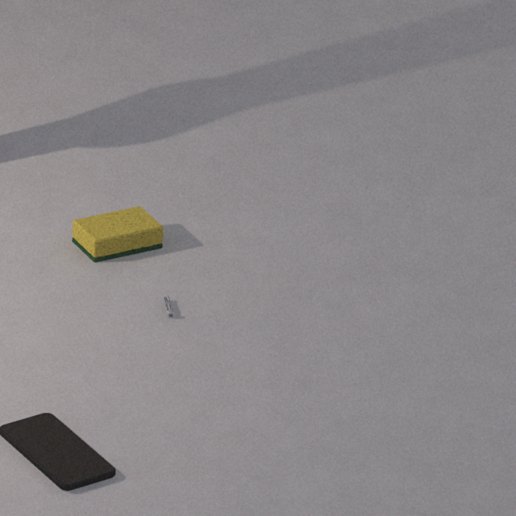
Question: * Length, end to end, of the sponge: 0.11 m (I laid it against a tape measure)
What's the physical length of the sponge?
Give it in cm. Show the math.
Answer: Real size = 11.0 cm (your figure)
Answer: 11.0 cm
